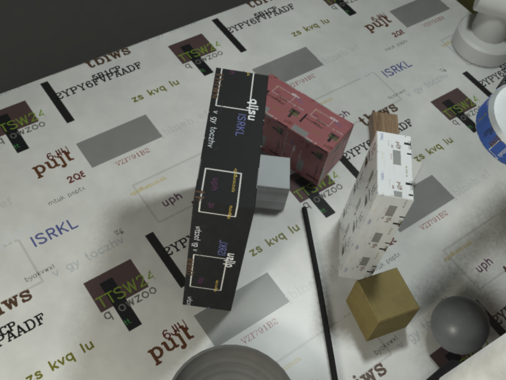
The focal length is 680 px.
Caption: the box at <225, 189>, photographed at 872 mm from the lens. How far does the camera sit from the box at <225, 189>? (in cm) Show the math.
Distance = 87.2 cm (your figure)
Answer: 87.2 cm
